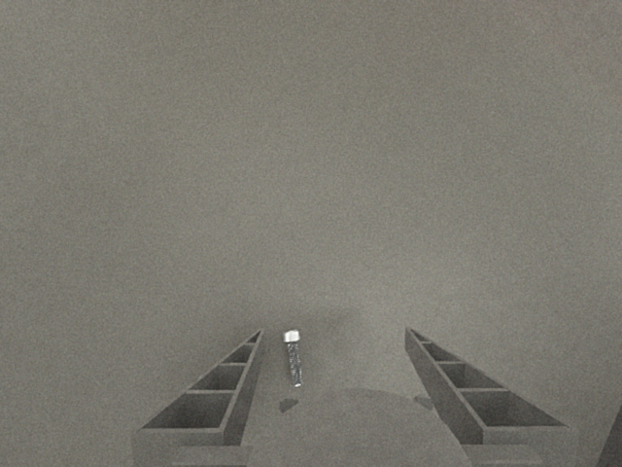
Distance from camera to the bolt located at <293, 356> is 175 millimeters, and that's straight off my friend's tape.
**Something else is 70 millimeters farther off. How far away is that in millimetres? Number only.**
245

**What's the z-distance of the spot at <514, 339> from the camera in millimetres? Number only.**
212

